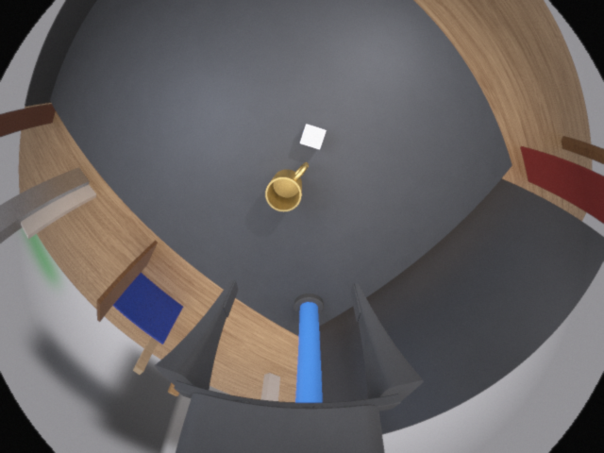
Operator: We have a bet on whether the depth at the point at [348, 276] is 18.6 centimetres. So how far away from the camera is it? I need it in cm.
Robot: 56.2
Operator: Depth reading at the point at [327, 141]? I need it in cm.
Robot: 40.8
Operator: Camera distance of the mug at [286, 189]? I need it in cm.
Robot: 45.3
